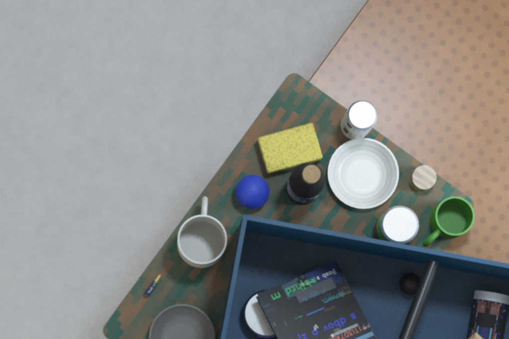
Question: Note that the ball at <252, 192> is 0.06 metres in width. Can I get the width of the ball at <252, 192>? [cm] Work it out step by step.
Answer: Real size = 6.0 cm (given)
Answer: 6.0 cm
